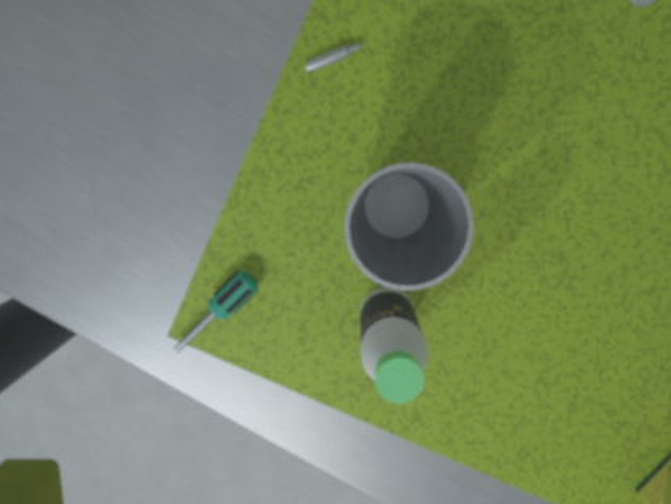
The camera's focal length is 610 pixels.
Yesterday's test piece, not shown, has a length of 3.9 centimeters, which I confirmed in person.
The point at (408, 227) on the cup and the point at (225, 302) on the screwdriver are 15.8 centimeters apart.
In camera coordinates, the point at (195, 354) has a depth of 52.4 centimeters.
